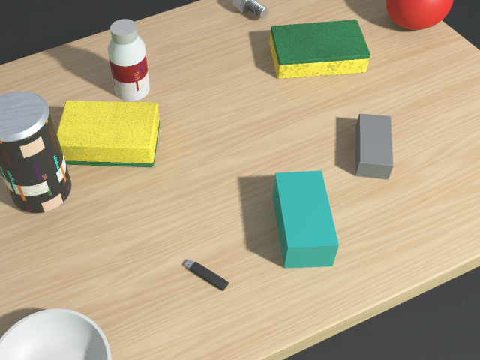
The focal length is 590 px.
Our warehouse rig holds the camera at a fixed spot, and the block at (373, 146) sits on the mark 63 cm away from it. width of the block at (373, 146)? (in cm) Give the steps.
Depth: about 63.0 cm (given)
Opposite edges: (355, 146), (391, 146)
Span in the image = 391 - 355 = 36 px
True span = depth * span in the image / focal length = 63.0 * 36 / 590 = 3.8 cm
